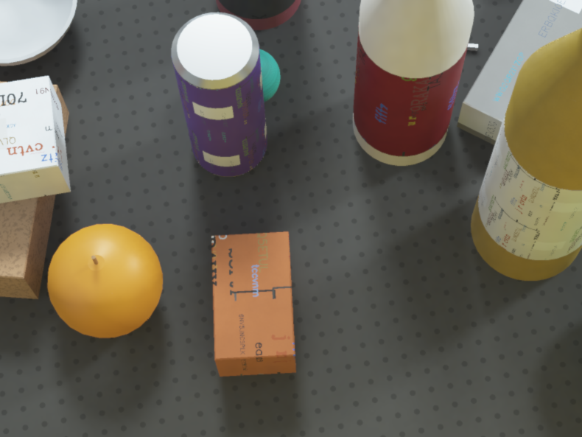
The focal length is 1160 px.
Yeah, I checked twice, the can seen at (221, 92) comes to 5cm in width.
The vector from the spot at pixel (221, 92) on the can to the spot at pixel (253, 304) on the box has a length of 13cm.
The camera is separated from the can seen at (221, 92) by 67cm.
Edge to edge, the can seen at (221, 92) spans 5cm.
